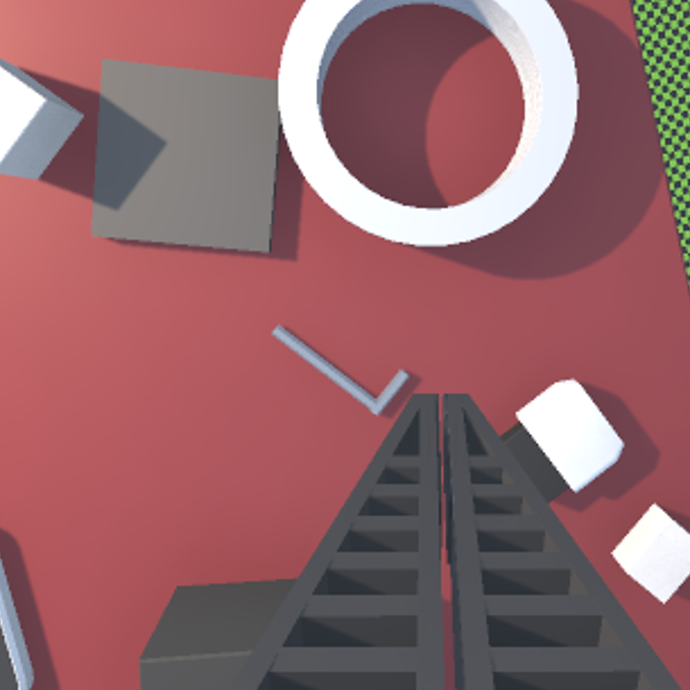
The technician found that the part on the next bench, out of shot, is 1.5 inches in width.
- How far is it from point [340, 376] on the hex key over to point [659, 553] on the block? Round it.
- 5 inches
